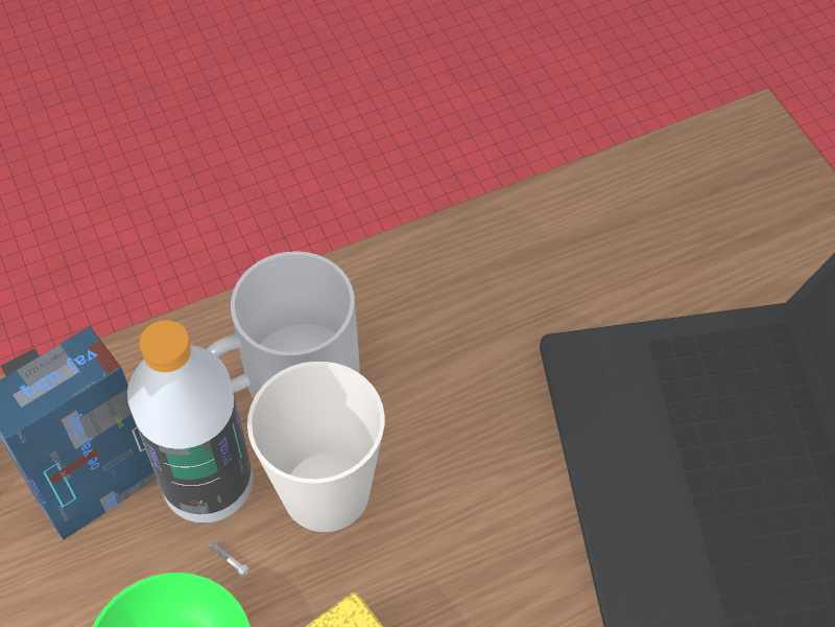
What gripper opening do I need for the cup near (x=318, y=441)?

Maybe 8.8cm.

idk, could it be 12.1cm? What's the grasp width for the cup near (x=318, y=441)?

It measures about 8.8cm.

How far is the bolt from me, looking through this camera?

It's roughly 96.3cm from the lens.

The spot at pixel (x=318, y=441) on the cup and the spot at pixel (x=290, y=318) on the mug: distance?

Around 11.4cm, point to point.

